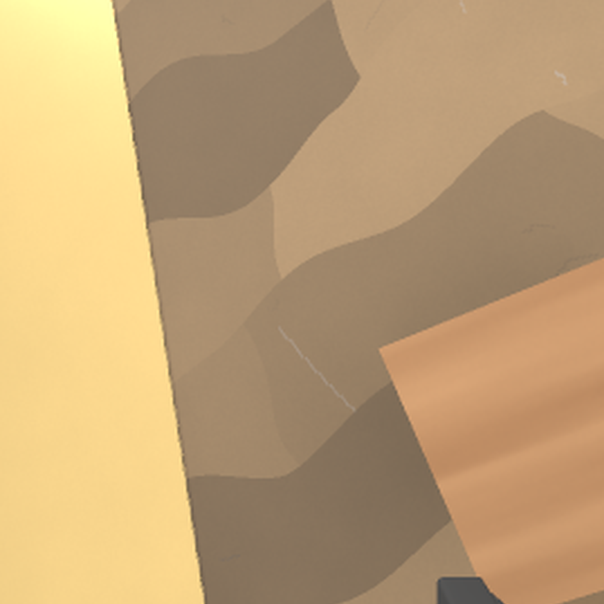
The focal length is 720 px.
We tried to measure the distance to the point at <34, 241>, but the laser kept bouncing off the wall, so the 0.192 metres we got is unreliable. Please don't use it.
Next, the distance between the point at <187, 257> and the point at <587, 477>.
0.091 metres
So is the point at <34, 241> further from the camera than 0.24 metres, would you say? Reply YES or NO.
NO
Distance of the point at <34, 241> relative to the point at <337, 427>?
0.081 metres
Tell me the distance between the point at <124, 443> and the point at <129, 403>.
0.009 metres
